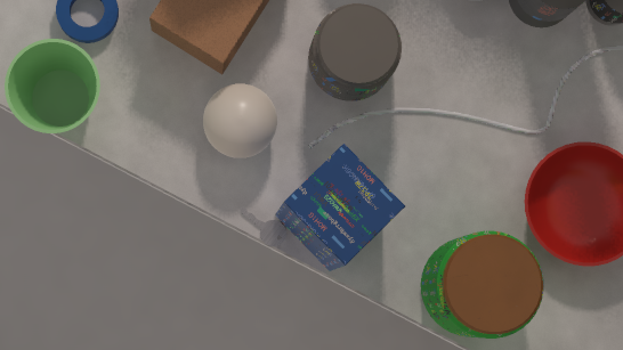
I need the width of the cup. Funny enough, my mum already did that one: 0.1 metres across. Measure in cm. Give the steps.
Physical size ≈ 10.0 cm (your figure)
No estimate is needed, so the answer is 10.0 cm.
